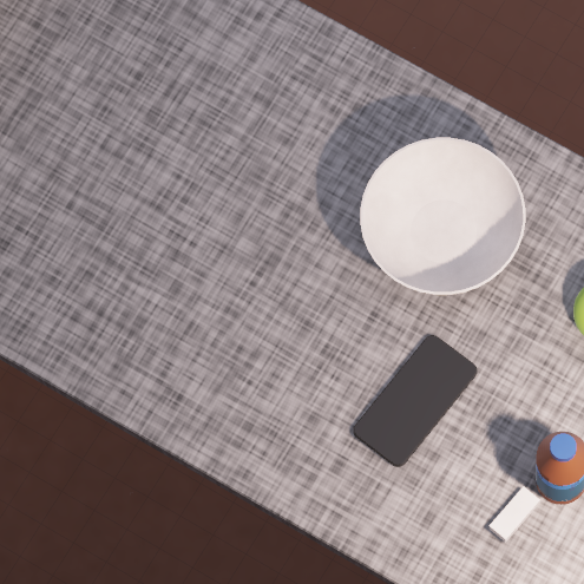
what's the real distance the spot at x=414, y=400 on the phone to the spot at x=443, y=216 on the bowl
About 0.23 m.
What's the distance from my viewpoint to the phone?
About 4.24 m.
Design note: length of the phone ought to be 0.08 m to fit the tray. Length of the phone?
About 0.16 m.
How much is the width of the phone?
About 0.07 m.
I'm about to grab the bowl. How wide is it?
About 0.19 m.
